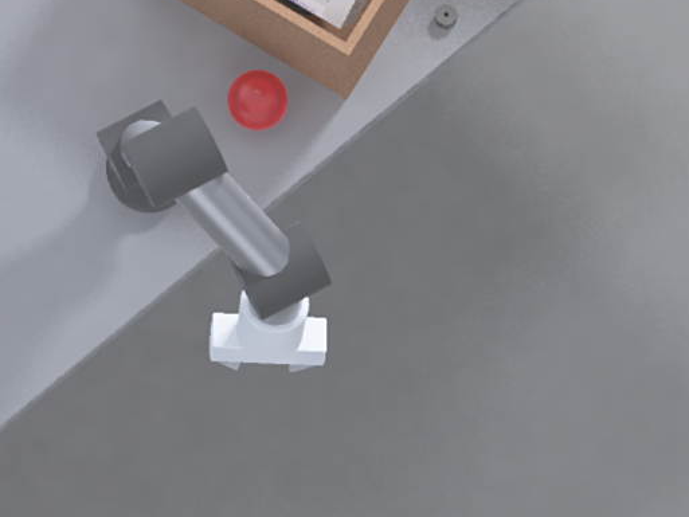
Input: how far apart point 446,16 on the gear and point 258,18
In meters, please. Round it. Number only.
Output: 0.3
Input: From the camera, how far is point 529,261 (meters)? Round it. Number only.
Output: 4.6
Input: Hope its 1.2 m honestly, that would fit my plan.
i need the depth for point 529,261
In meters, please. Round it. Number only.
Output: 4.6
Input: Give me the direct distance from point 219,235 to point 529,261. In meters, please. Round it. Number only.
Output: 1.4
